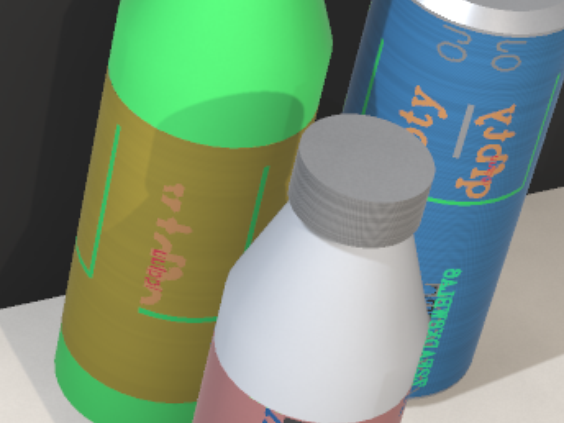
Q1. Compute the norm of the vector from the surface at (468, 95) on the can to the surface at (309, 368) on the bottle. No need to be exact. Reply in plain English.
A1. Roughly 10 cm in a straight line.

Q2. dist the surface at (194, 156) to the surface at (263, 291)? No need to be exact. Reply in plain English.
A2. ~6 cm

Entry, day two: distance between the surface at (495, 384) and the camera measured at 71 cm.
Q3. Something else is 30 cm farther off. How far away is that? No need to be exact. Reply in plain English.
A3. That comes to 101 cm.

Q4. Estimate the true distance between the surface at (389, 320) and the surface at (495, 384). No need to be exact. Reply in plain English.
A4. 16 cm

